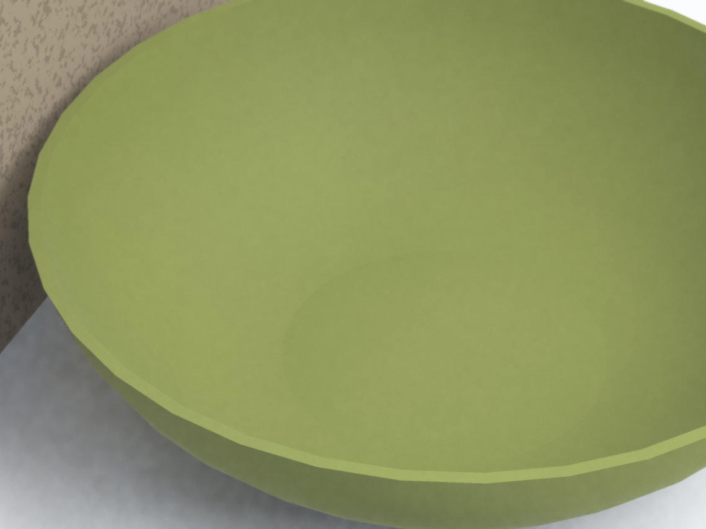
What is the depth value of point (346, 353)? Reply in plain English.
The camera is separated from point (346, 353) by 55.8 centimeters.

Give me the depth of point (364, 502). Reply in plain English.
Point (364, 502) has a depth from the camera of 46.5 centimeters.

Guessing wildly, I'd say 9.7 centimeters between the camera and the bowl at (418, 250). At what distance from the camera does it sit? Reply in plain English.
The distance between the lens and the bowl at (418, 250) is 58.9 centimeters.

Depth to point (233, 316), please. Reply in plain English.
The camera is separated from point (233, 316) by 56.6 centimeters.

